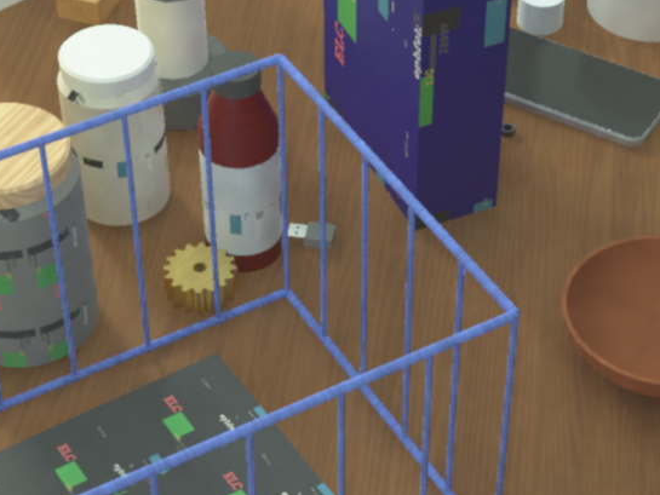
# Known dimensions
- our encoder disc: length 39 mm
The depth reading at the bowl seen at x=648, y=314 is 1133 mm.
